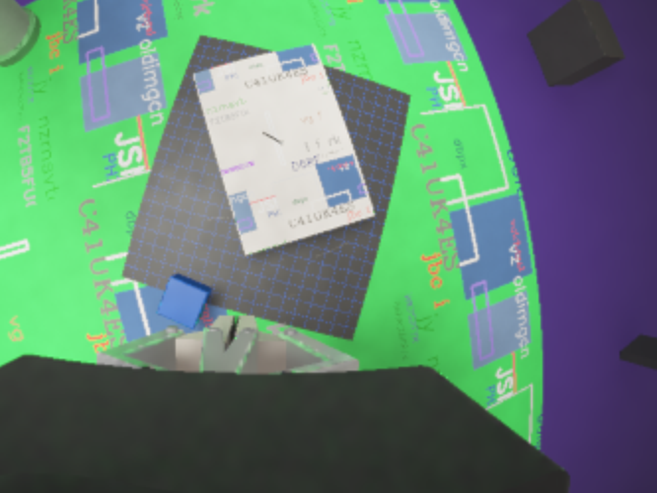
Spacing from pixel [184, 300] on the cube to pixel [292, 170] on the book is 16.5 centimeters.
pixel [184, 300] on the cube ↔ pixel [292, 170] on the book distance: 16.5 centimeters
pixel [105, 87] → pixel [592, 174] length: 165.1 centimeters
